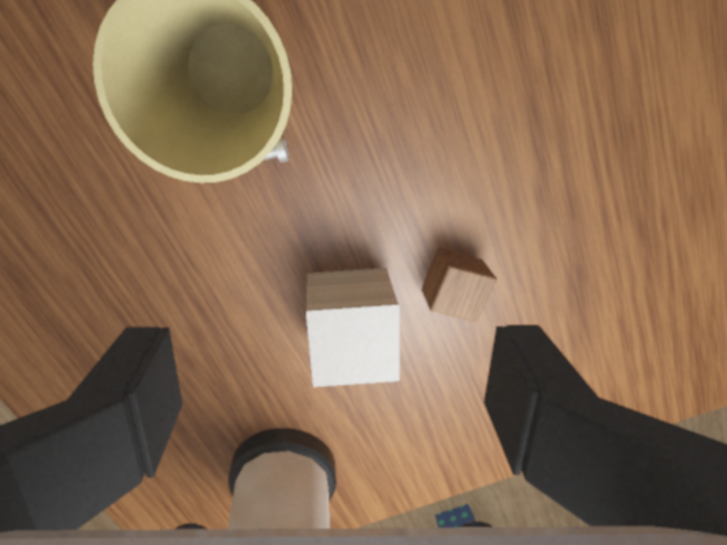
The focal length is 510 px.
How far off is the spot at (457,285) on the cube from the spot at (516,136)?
4 in

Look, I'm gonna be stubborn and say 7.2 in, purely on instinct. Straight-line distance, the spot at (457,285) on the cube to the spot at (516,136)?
4 in

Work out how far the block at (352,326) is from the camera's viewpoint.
12.4 in

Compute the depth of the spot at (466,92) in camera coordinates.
12.6 in

